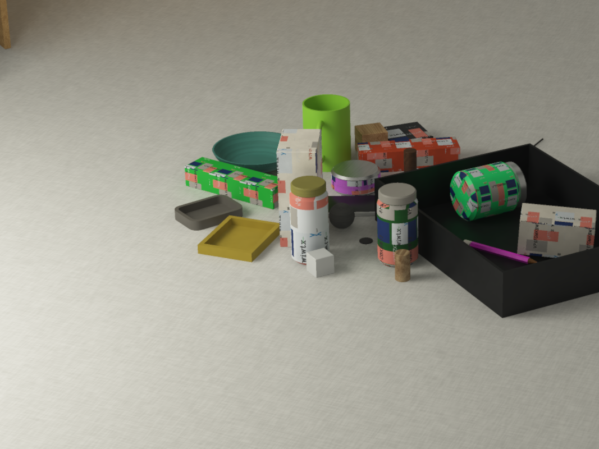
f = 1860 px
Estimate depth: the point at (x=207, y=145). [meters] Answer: 3.41
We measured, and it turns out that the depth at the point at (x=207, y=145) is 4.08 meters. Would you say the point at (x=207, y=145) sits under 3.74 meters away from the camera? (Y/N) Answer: N.
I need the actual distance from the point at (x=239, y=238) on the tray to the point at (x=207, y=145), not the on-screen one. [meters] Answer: 0.5
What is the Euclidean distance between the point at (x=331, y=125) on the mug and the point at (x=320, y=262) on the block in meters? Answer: 0.5
